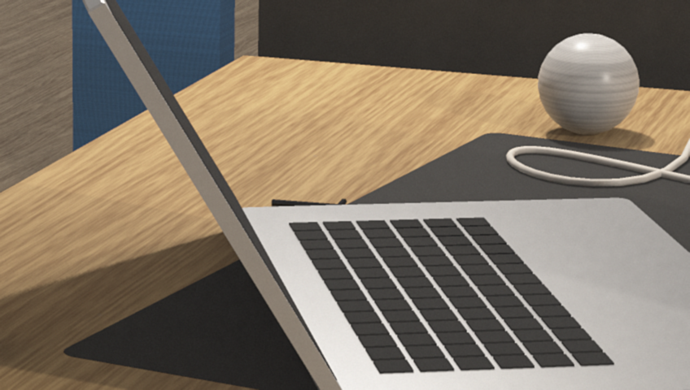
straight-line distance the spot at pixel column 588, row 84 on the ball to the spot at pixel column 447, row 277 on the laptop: 0.38 metres
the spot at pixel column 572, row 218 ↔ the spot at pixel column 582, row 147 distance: 0.23 metres
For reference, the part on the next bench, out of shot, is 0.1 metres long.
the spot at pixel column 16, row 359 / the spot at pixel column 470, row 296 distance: 0.23 metres
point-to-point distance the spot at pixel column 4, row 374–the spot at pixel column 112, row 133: 0.5 metres
